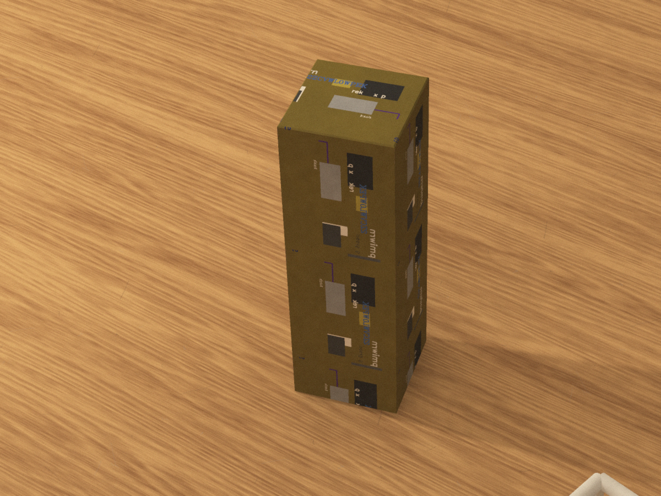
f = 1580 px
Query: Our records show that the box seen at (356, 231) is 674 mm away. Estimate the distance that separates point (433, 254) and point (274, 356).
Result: 109 mm
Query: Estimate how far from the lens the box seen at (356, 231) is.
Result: 674 mm
